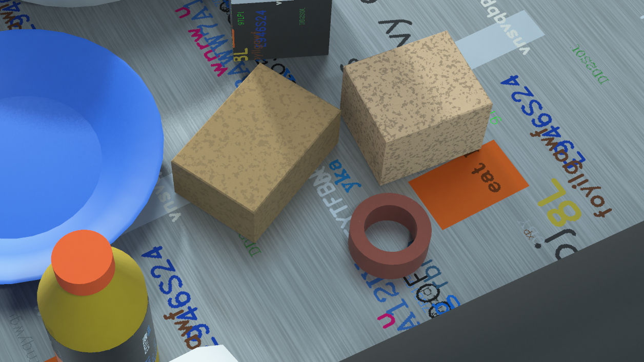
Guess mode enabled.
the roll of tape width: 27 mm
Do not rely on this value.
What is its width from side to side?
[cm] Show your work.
Distance from the camera ≈ 74.6 cm
Edges: (349, 231), (430, 241)
Apparent size = √((430 − 349)² + (241 − 231)²) = 82 px
Focal length ≈ 1250 px
Actual size = distance from the camera × apparent size / focal length = 74.6 × 82 / 1250 = 4.9 cm
